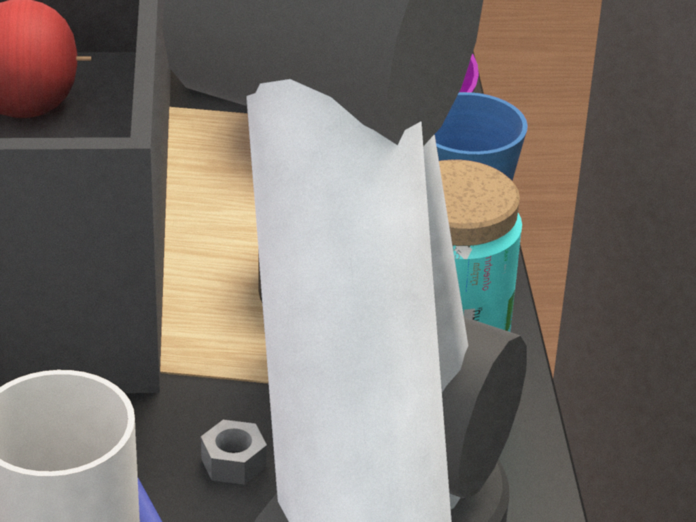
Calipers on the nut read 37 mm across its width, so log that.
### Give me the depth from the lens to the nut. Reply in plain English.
The camera is 1065 mm from the nut.

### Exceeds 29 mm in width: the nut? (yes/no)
Yes

